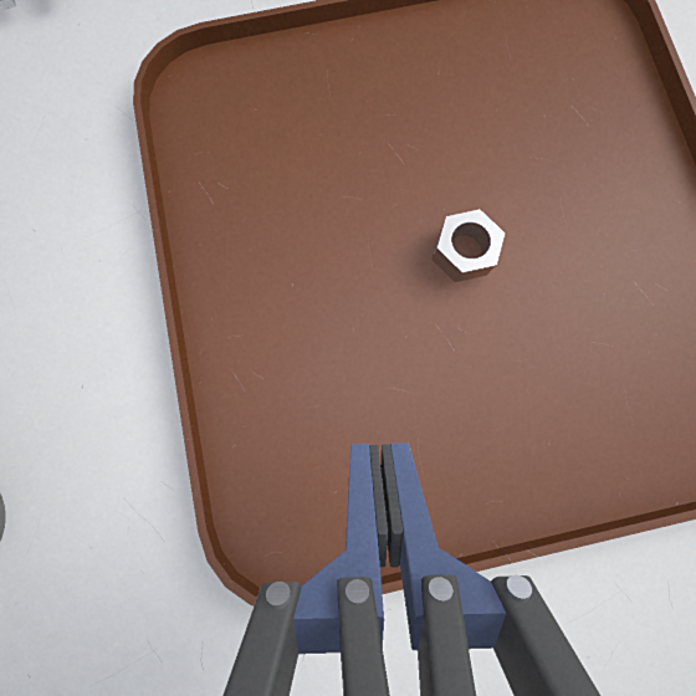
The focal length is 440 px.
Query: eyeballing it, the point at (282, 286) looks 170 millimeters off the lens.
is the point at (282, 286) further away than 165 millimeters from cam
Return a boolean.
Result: True
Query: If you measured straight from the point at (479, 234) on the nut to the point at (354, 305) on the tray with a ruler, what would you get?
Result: 63 millimeters
